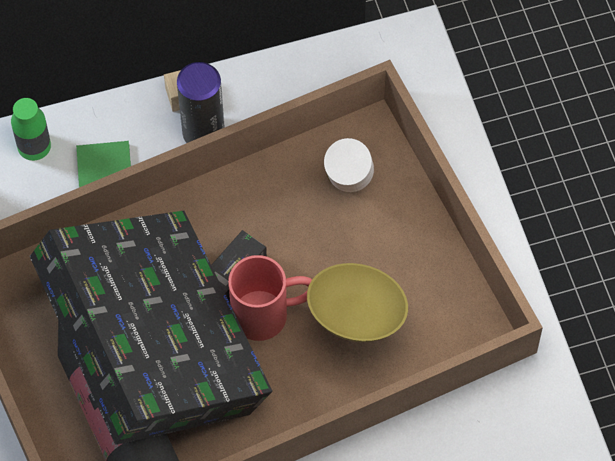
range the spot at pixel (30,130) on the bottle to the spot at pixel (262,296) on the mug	0.35 metres
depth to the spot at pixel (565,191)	3.42 metres
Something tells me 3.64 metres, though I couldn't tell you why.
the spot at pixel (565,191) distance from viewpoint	3.42 metres
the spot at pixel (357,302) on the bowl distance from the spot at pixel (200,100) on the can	0.31 metres
